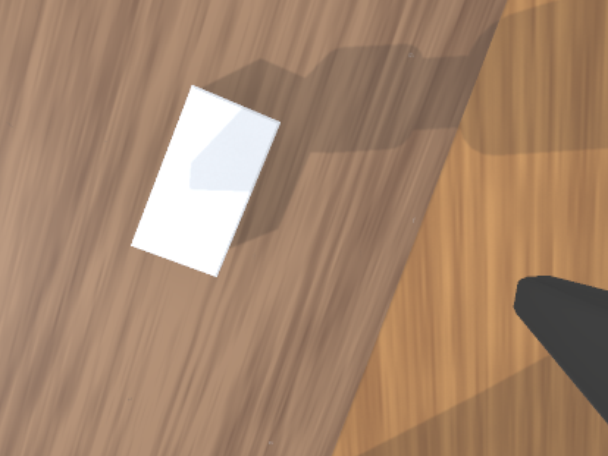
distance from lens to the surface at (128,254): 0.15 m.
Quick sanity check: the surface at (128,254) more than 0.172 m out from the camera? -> no
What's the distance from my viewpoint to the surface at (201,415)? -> The depth is 0.167 m.
